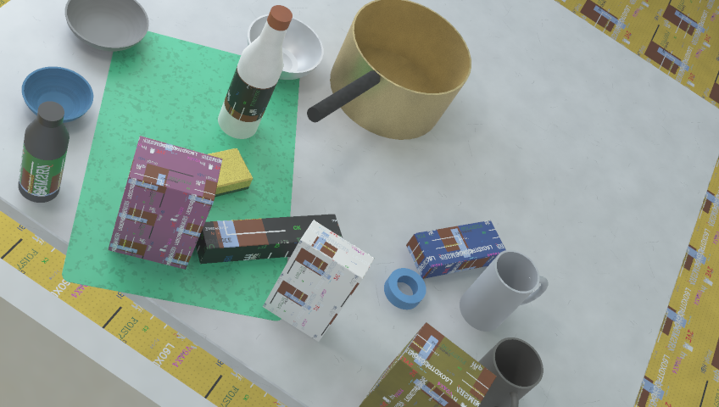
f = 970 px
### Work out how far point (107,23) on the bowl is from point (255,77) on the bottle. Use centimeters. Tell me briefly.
About 29cm, straight-line.

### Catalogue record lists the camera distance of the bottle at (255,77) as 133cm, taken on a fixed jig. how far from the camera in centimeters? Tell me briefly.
Depth: 133cm.

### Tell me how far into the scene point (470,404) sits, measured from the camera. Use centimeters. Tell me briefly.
Depth: 114cm.

